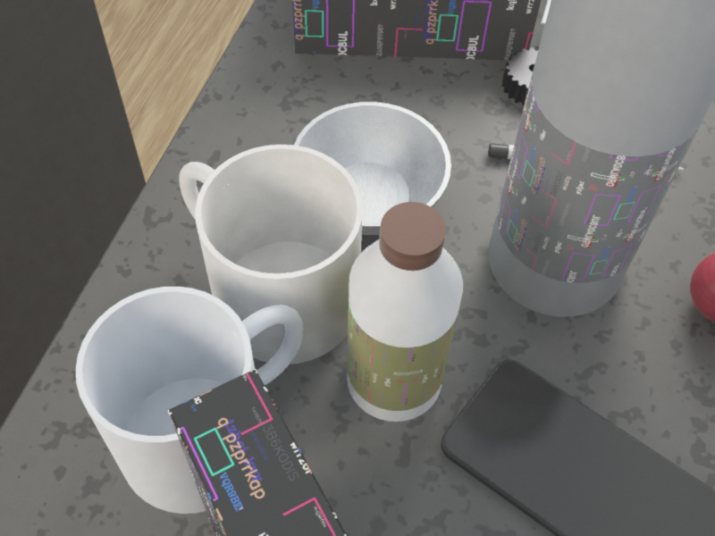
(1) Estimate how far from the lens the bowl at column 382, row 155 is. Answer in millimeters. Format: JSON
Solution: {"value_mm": 621}
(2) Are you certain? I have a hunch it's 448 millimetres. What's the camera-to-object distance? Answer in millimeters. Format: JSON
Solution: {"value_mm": 621}
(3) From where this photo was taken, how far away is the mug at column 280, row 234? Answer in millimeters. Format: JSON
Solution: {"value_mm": 577}
